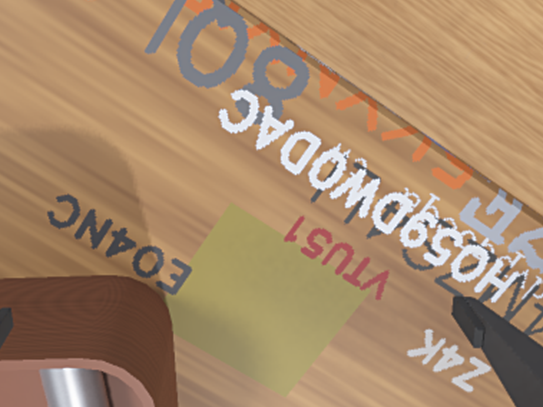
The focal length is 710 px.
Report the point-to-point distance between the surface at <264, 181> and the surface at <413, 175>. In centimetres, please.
Approx. 5.1 cm
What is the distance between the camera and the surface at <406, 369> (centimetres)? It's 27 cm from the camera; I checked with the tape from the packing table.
27 cm
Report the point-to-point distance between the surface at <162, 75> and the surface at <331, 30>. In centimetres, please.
Approx. 95.7 cm
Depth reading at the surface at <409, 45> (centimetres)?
Approx. 116.4 cm
